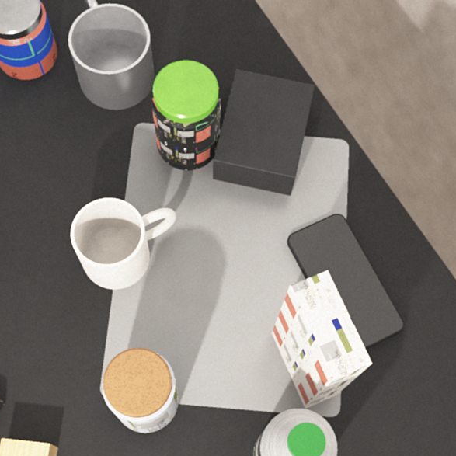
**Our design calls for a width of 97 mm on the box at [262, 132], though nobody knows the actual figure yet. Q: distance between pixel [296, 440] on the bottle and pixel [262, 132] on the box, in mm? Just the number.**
356

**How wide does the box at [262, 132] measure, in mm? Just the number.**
88

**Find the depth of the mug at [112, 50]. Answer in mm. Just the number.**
952

